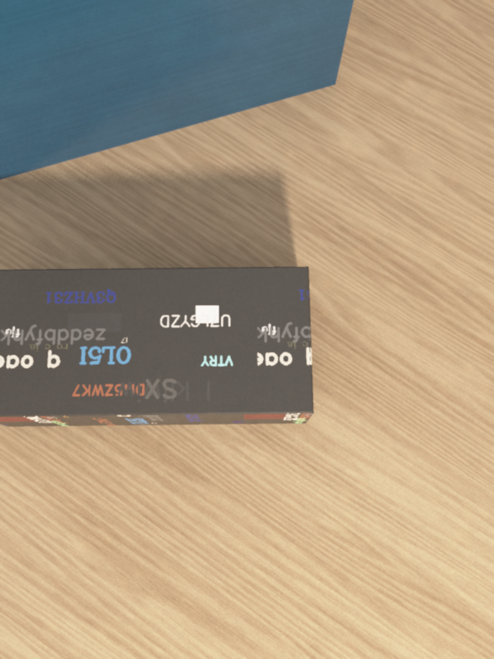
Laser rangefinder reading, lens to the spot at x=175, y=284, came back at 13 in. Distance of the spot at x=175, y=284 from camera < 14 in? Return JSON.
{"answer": true}
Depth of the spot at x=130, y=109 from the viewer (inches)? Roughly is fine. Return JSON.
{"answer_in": 14}
